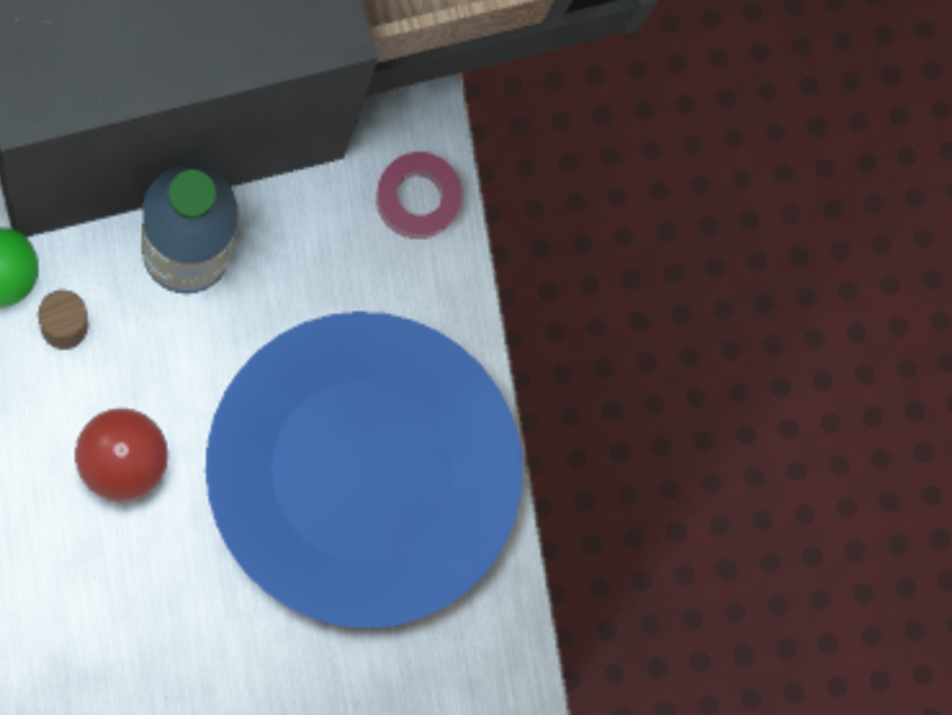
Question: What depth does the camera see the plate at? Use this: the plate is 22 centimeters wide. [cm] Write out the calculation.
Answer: Actual span ≈ 22.0 cm, as given
Endpoints: (207, 469), (521, 469)
Apparent span = 521 − 207 = 314 px
Focal length ≈ 2860 px
Depth = focal length × actual span / apparent span = 2860 × 22.0 / 314 = 200.4 cm
